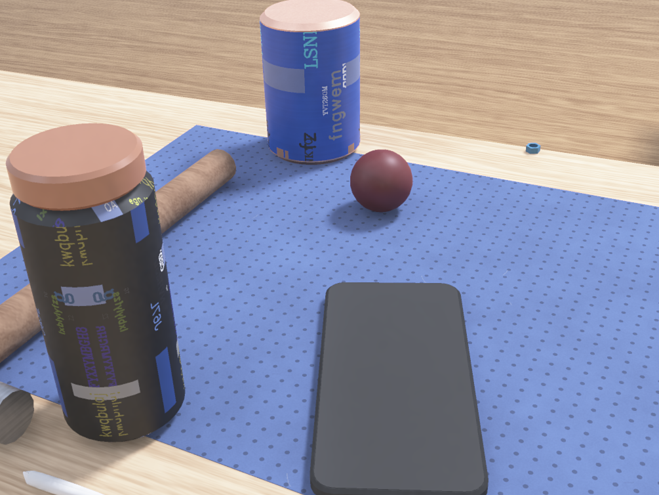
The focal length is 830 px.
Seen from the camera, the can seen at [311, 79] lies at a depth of 60 centimeters.
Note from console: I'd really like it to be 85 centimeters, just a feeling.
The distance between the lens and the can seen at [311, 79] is 60 centimeters.
